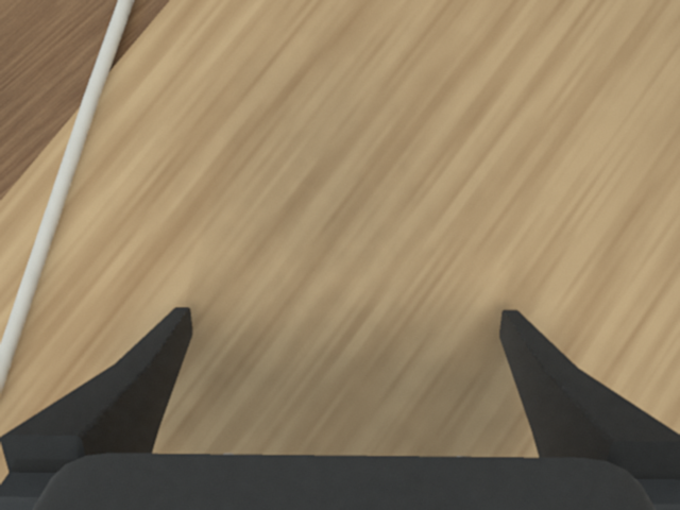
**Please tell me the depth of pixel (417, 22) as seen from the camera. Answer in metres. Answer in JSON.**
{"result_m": 0.175}

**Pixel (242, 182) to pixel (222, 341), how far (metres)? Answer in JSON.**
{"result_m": 0.044}

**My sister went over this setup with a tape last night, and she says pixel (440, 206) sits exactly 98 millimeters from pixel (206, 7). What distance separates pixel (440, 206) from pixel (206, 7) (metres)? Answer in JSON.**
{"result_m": 0.098}

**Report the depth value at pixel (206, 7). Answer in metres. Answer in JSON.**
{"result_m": 0.193}

